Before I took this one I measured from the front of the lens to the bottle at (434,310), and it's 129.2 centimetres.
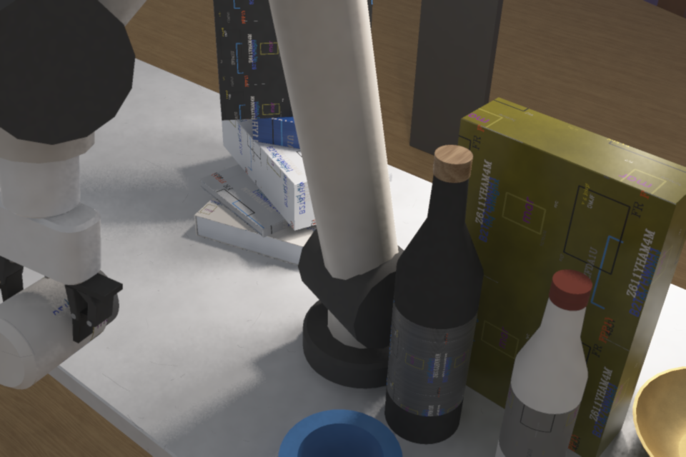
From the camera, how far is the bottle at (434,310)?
That's 129.2 centimetres.
